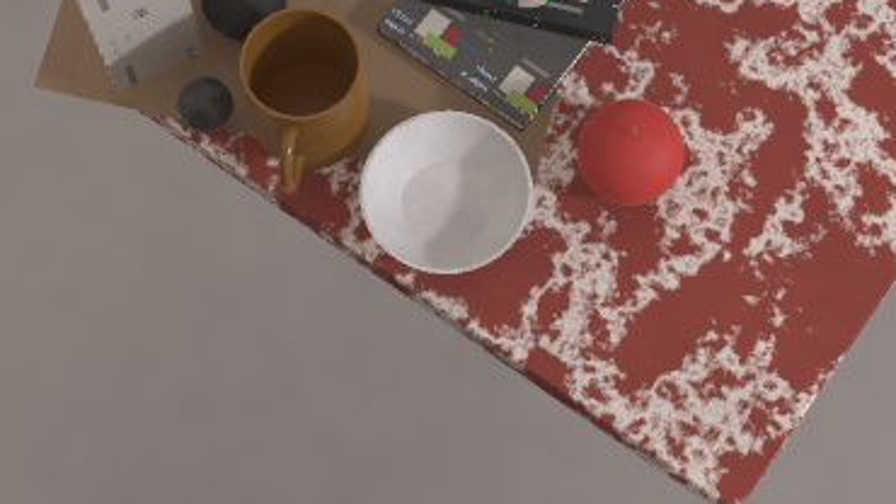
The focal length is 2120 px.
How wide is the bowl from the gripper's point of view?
Approximately 0.4 feet.
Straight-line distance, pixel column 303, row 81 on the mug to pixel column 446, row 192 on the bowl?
Approximately 0.5 feet.
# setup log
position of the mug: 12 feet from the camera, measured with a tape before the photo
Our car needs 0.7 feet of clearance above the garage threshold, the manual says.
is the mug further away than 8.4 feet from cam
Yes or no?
Yes.
